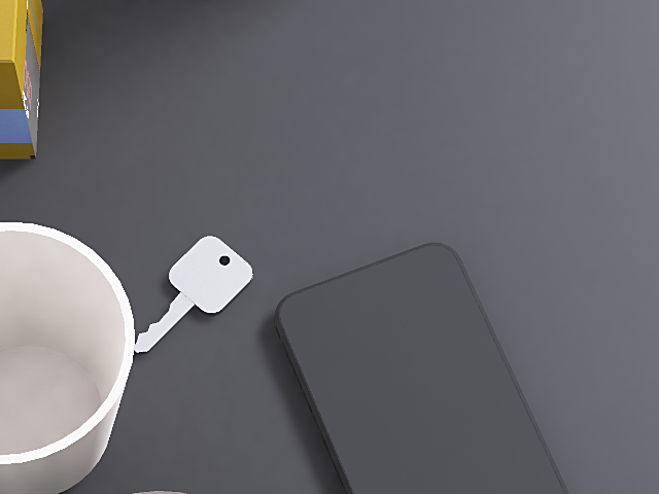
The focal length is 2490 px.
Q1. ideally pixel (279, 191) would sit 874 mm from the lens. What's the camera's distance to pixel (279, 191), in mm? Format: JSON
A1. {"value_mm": 921}

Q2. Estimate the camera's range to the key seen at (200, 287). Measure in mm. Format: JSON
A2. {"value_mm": 902}

